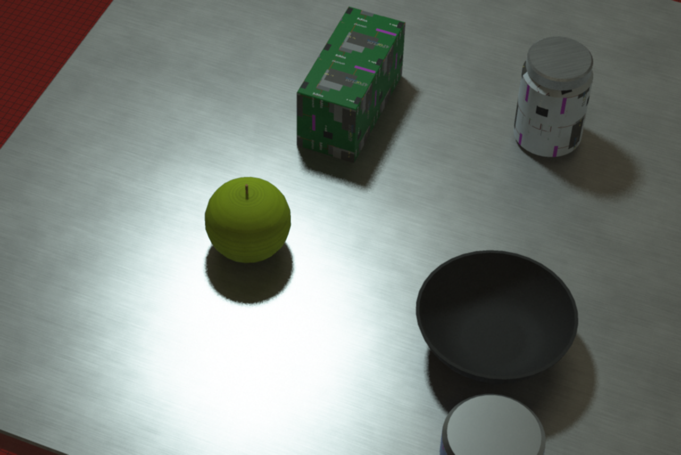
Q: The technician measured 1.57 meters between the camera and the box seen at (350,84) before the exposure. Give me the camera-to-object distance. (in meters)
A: 1.57 meters
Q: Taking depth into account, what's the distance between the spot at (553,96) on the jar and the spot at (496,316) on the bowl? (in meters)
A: Around 0.23 meters
